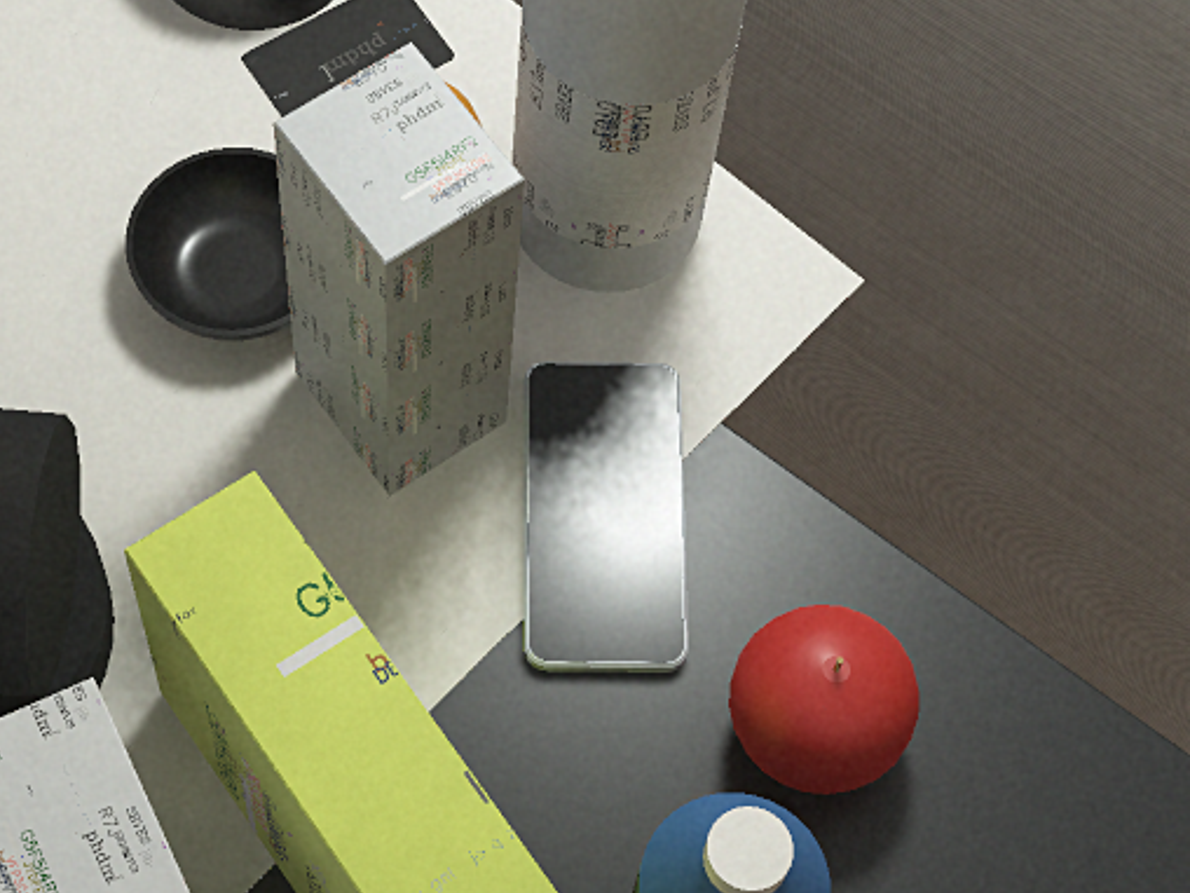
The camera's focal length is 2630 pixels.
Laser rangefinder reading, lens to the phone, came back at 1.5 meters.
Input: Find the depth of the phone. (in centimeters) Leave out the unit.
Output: 150
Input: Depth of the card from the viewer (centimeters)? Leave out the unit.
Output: 164.2
